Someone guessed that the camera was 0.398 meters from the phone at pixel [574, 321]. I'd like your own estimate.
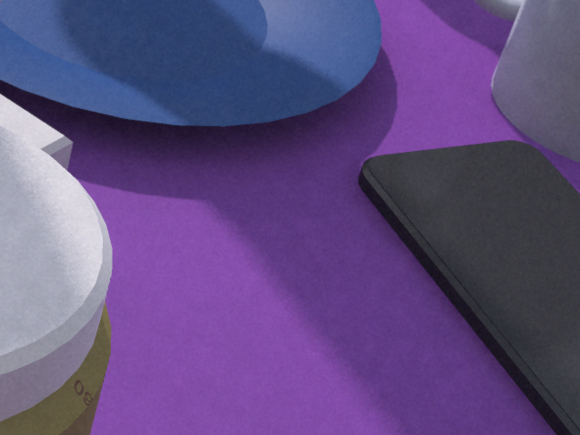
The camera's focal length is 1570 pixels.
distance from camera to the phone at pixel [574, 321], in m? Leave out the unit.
0.484

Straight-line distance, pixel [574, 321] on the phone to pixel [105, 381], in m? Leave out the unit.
0.151

